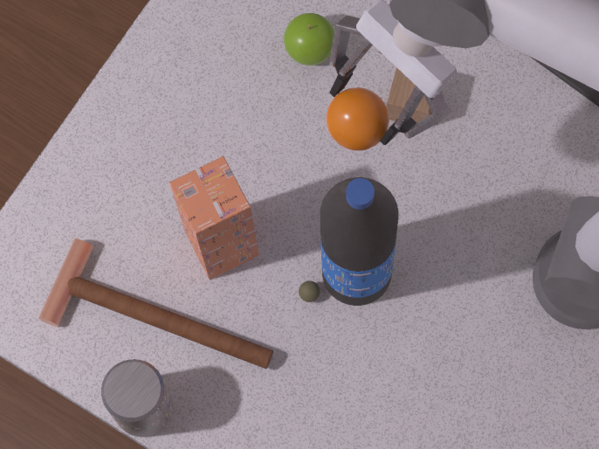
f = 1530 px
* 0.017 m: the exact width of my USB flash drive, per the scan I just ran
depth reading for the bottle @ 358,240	1.68 m
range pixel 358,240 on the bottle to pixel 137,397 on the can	0.33 m
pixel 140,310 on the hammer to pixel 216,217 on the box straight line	0.21 m
